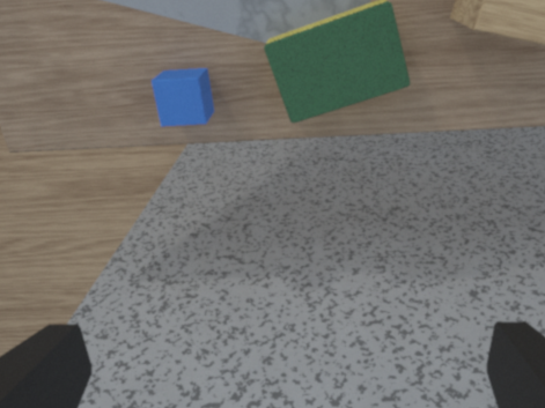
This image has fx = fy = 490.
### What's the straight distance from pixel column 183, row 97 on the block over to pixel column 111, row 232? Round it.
The distance is about 112 cm.

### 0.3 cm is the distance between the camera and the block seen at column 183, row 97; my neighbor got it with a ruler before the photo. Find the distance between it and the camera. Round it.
I think there's been a mix-up: it looks like 37 cm, not 0.3 cm.

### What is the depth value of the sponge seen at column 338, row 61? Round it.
Around 35 cm.

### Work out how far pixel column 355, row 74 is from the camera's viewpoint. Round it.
It's 36 cm away.

